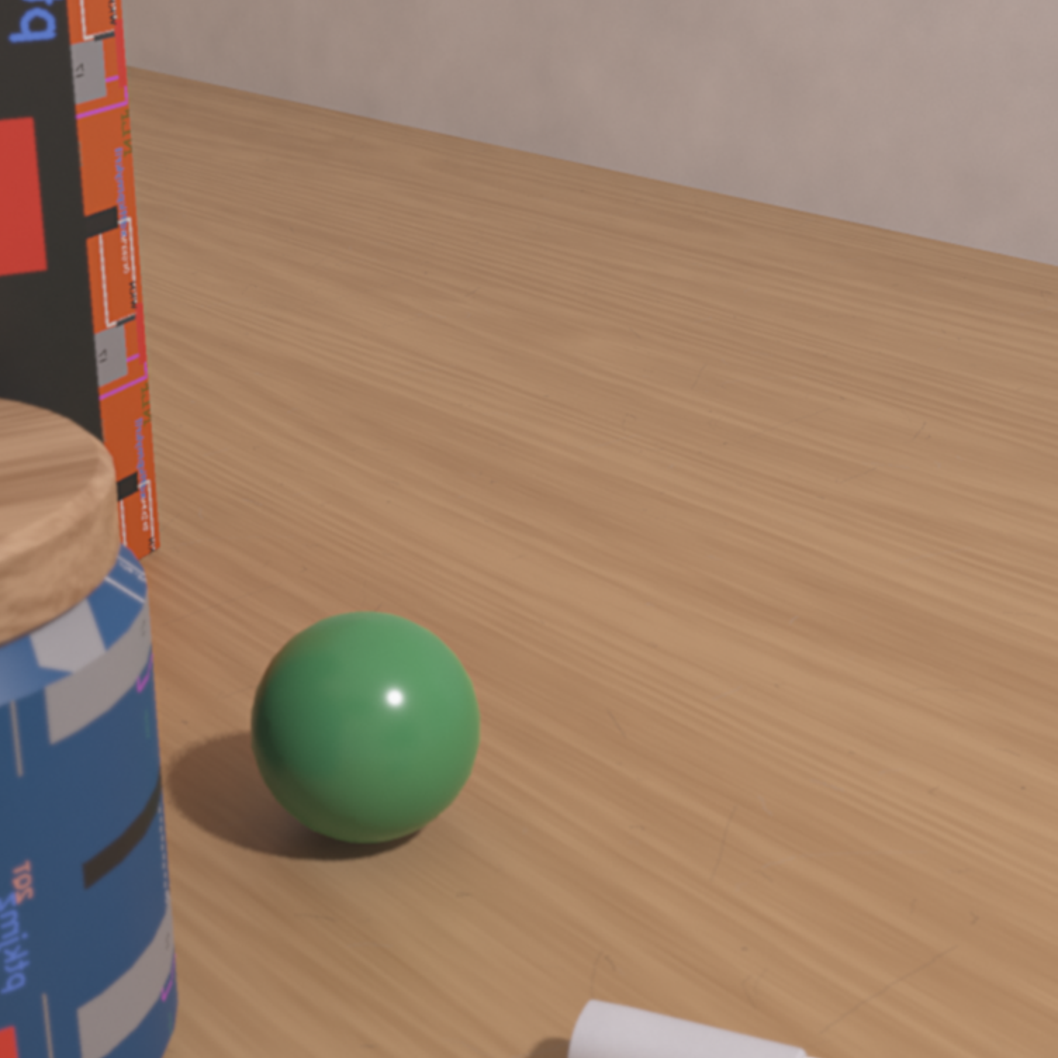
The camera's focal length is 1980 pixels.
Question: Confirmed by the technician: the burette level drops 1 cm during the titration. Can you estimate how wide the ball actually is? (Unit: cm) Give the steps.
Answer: Depth ≈ 35.7 cm
Opposite edges: (284, 645), (447, 808)
Size in the image = √((447 − 284)² + (808 − 645)²) = 231 px
Real size = depth × size in the image / focal length = 35.7 × 231 / 1980 = 4.2 cm
